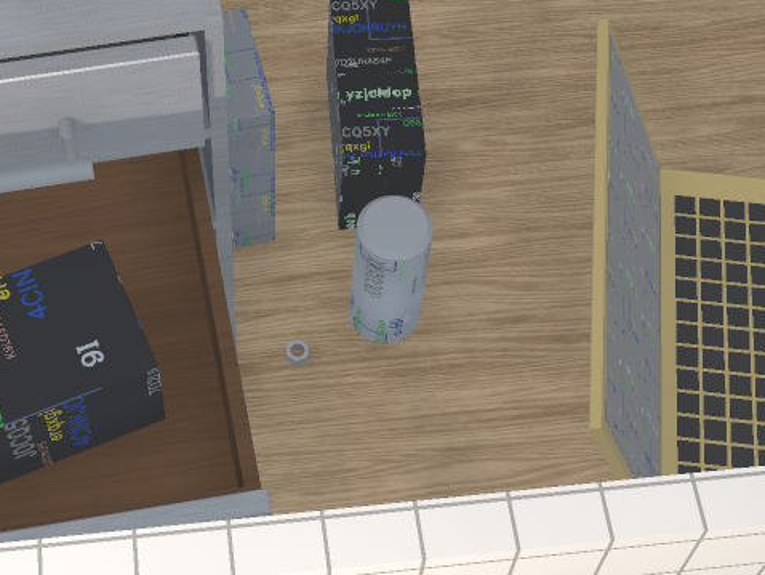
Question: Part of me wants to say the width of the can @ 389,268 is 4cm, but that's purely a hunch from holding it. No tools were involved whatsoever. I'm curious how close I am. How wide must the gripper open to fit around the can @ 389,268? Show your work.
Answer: Depth ≈ 113.8 cm
Edge pixels: (355, 265), (425, 274)
Size in pixels = √((425 - 355)² + (274 - 265)²) = 71 px
Focal length ≈ 1620 px
Physical size = depth · size in pixels / focal length = 113.8 · 71 / 1620 = 5.0 cm
